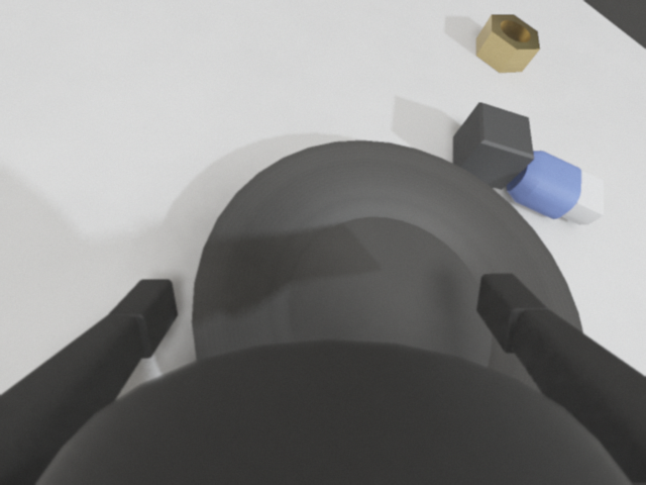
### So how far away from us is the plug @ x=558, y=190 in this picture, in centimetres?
17.9 cm

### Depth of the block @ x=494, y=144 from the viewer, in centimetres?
17.3 cm

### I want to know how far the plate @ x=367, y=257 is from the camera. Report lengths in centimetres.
15.8 cm

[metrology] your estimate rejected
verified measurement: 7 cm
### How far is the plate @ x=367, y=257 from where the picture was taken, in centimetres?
7 cm

